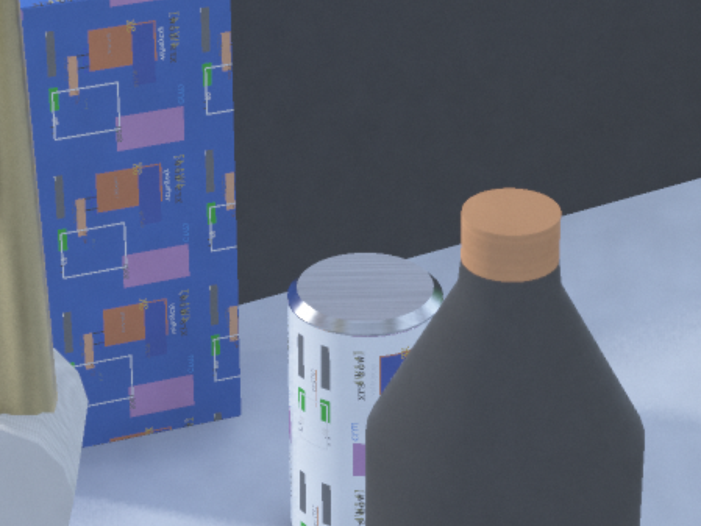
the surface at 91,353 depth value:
127.6 centimeters.
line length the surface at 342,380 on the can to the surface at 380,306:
3.4 centimeters.
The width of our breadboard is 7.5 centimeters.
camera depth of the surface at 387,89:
153.3 centimeters.
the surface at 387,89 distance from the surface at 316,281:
36.1 centimeters.
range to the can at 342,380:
117 centimeters.
